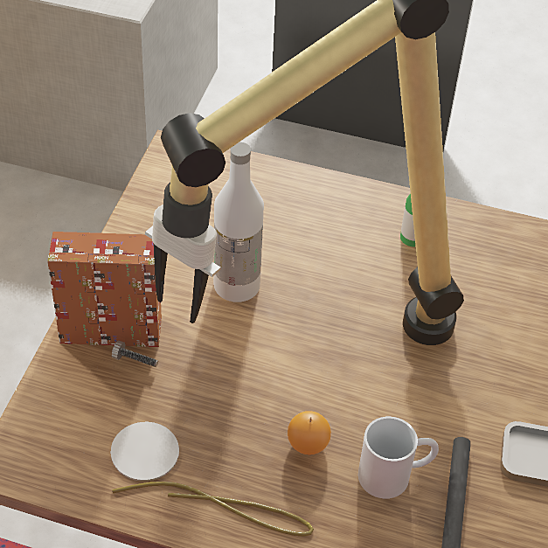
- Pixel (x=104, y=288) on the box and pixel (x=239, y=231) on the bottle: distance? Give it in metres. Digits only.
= 0.22
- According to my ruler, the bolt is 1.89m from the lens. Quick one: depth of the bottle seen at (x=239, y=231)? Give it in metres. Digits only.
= 1.86
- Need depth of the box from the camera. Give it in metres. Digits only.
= 1.82
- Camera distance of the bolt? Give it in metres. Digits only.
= 1.89
